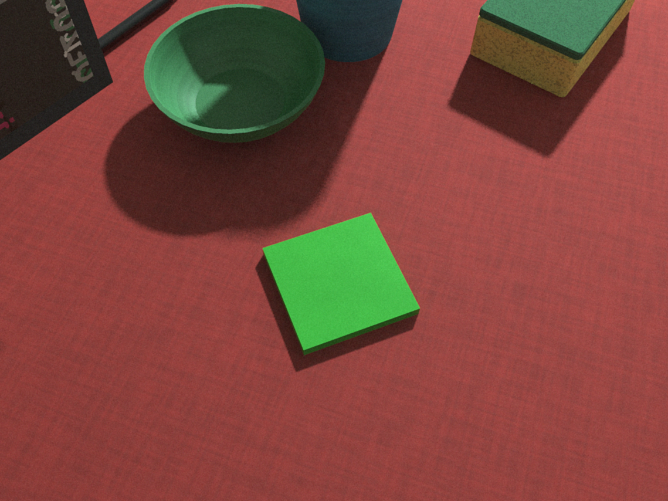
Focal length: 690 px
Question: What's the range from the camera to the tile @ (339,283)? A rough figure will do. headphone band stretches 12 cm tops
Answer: The camera is separated from the tile @ (339,283) by 37 cm.

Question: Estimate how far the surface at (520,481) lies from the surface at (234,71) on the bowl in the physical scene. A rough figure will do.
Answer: From the surface at (234,71) on the bowl to the surface at (520,481) it is 31 cm.

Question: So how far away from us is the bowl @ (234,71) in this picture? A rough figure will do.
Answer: Seen from the camera, the bowl @ (234,71) lies at a depth of 46 cm.

